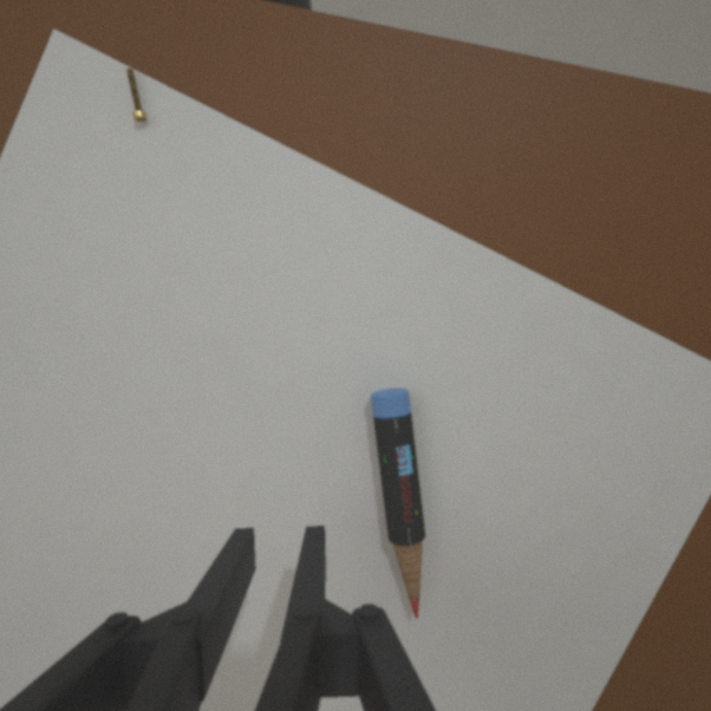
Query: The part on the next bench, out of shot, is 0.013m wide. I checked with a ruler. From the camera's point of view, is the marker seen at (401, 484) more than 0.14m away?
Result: yes
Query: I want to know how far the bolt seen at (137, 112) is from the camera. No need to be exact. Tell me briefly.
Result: Along the camera's viewing axis, the bolt seen at (137, 112) is 0.2m out.
